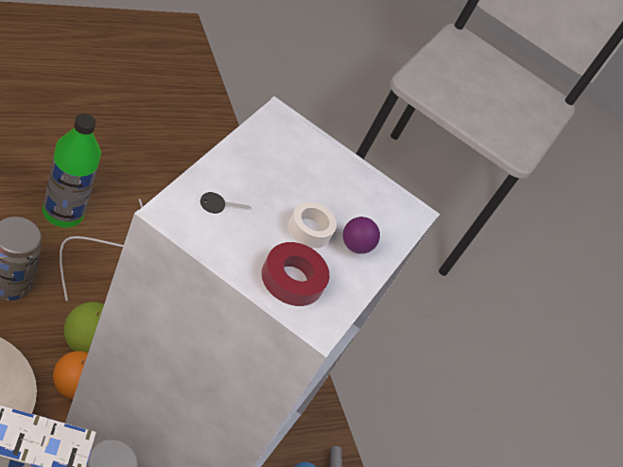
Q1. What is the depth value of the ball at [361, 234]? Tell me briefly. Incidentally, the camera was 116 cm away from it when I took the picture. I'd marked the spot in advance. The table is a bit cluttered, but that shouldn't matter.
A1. Based on your figure, 116 cm.

